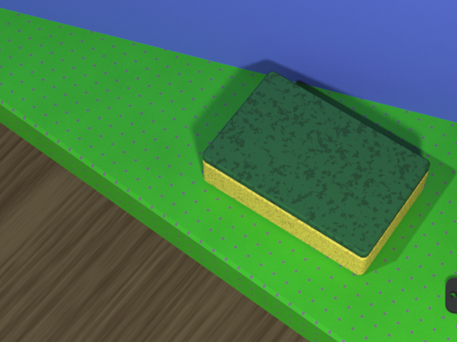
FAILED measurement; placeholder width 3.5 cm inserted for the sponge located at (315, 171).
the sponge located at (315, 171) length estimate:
10.9 cm.
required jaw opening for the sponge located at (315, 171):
7.4 cm.
